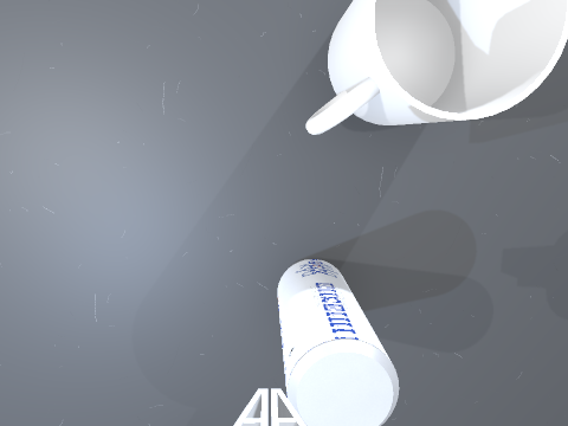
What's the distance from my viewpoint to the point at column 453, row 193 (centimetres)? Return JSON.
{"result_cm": 31.5}
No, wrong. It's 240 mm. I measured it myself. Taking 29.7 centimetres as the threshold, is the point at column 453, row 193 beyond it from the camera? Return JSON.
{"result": false}
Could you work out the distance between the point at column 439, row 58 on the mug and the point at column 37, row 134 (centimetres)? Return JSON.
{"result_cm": 22}
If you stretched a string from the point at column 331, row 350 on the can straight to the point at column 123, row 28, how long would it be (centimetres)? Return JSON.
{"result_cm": 18.9}
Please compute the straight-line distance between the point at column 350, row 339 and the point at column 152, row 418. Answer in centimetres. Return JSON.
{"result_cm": 17.5}
